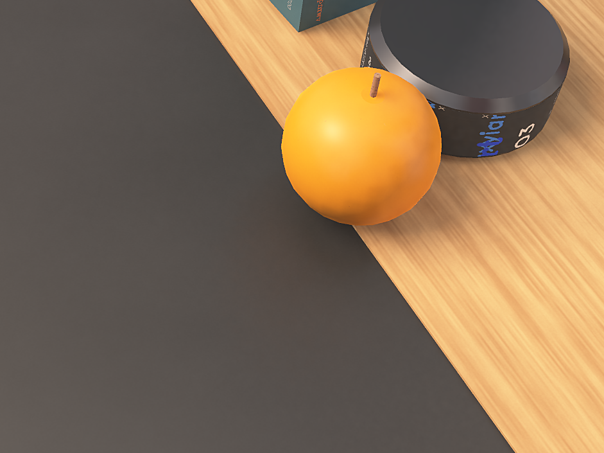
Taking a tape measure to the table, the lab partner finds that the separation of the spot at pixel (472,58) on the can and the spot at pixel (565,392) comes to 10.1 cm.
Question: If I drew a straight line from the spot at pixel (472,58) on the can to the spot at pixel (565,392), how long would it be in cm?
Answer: 10.1cm

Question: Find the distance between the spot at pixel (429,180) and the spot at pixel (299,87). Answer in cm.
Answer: 6.7cm

